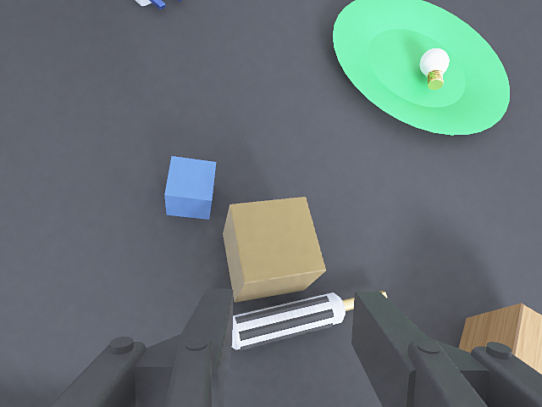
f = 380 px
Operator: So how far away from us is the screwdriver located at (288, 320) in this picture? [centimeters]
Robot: That's 22.6cm.
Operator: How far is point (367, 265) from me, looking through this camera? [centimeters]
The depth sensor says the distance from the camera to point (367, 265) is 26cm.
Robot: You said it's 26cm.
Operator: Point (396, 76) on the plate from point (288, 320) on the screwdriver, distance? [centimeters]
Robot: It comes to 25.2cm.
